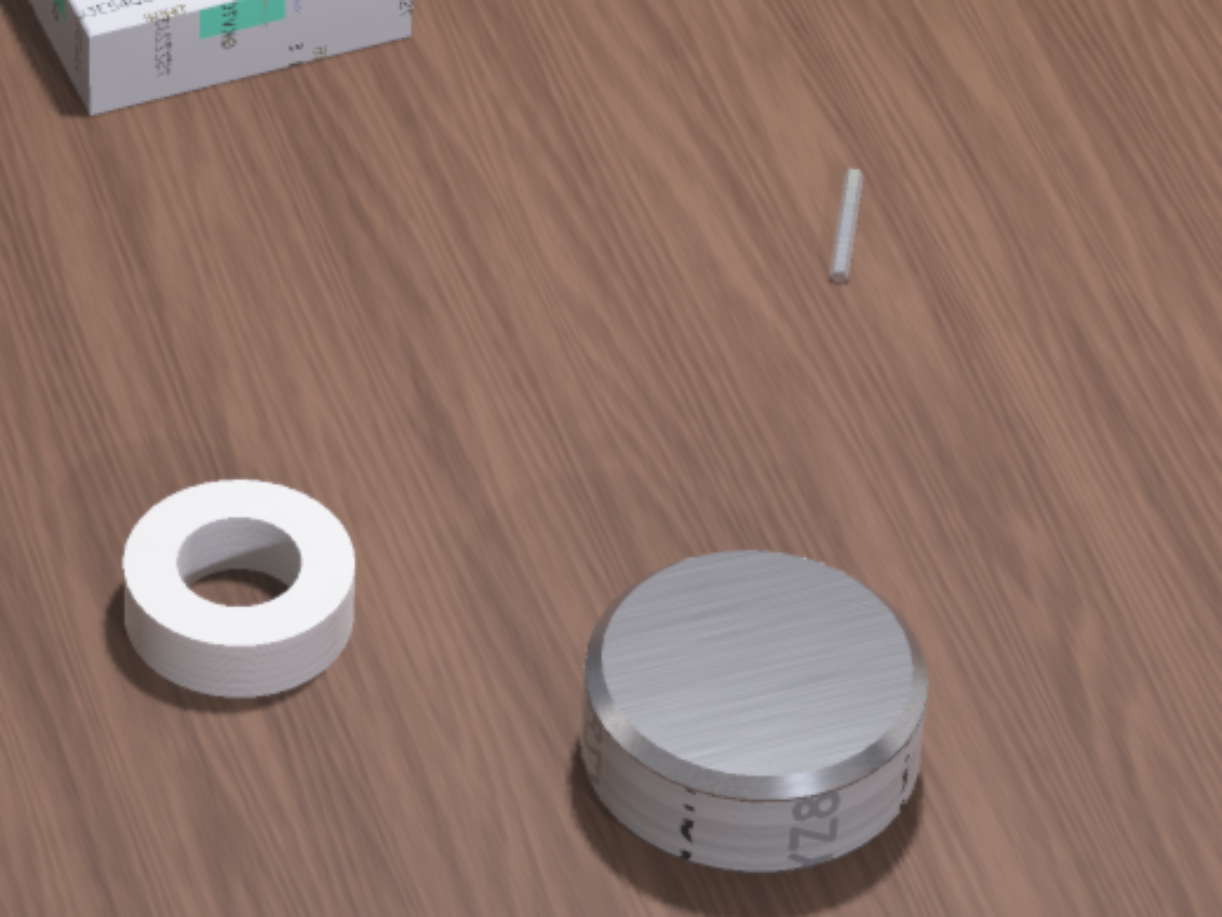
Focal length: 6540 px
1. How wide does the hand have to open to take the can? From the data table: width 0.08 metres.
0.08 metres
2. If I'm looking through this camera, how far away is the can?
1.54 metres
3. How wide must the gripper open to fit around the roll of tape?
0.06 metres
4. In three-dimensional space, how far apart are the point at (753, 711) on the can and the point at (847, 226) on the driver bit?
0.2 metres
